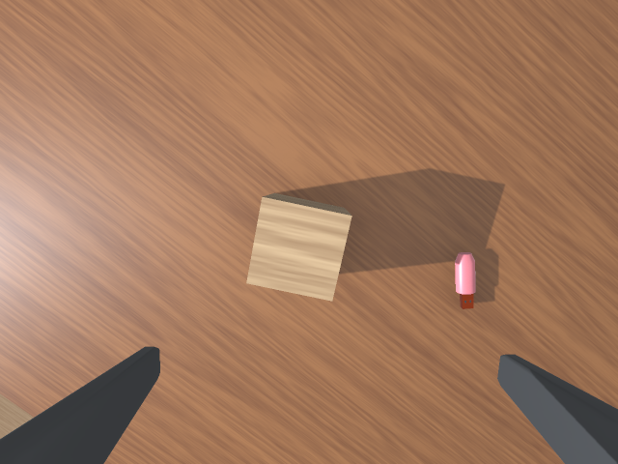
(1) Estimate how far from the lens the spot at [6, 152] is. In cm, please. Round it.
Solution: Around 23 centimetres.
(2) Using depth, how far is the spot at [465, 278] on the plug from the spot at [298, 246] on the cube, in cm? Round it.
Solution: approx 13 centimetres
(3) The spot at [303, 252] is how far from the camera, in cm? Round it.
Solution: 19 centimetres from the camera.
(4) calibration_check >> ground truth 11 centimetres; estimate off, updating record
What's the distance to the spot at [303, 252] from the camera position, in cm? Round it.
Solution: The camera is 11 centimetres from the spot at [303, 252].
